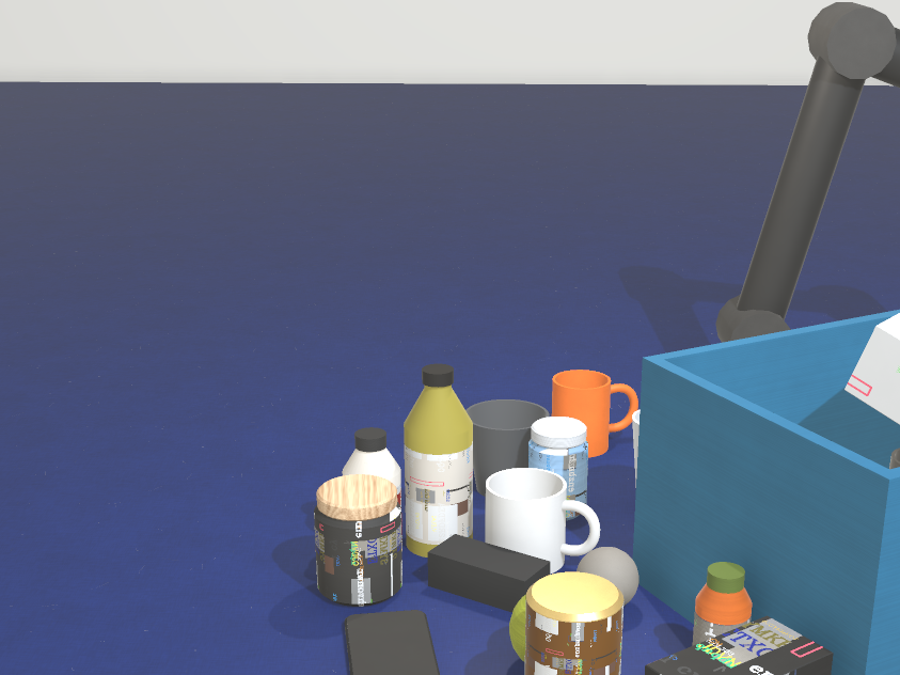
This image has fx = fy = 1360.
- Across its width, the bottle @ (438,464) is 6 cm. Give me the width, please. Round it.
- 6 cm
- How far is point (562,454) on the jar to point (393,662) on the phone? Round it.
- 31 cm
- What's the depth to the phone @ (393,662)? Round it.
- 106 cm
